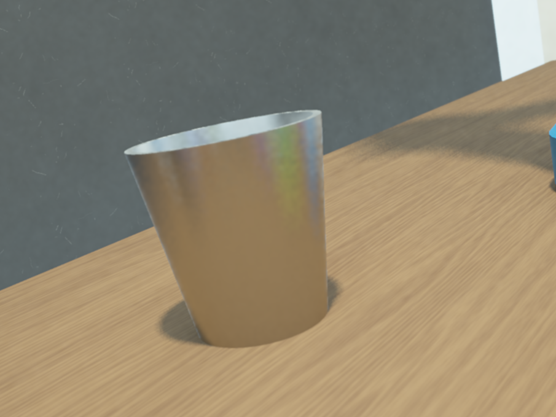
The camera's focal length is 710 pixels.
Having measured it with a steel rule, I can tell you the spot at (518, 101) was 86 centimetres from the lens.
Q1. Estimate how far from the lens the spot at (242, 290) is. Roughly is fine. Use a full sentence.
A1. The spot at (242, 290) sits 28 centimetres from the camera.

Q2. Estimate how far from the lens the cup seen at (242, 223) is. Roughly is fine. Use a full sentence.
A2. The camera sees the cup seen at (242, 223) at a depth of 27 centimetres.

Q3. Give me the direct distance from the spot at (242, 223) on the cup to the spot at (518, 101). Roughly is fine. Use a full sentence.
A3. Measured in 3D, the distance from the spot at (242, 223) on the cup to the spot at (518, 101) is 68 centimetres.

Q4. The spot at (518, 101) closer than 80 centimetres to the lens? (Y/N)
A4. N.

